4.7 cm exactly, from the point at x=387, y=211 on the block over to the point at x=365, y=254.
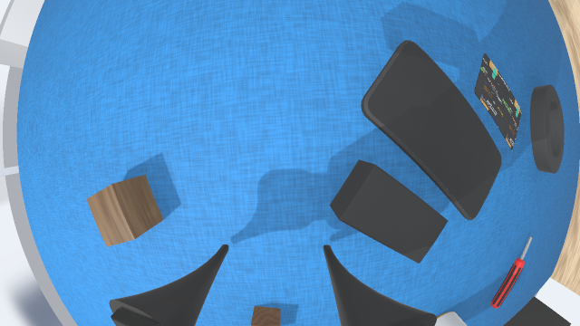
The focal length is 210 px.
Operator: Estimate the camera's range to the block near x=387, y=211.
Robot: 9.2 cm.
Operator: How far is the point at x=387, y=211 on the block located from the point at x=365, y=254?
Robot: No need to estimate: it's 4.7 cm.
